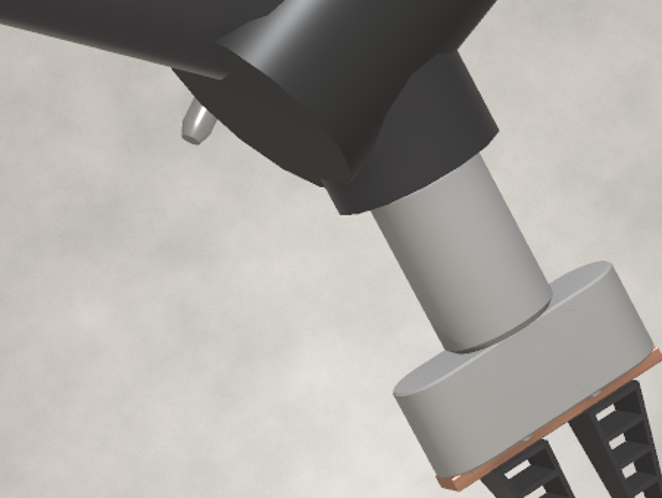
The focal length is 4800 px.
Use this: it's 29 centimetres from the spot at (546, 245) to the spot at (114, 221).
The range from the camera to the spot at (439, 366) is 256 centimetres.
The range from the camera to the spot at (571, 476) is 315 centimetres.
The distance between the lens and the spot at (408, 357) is 318 centimetres.
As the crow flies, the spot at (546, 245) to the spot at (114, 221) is 29 centimetres.
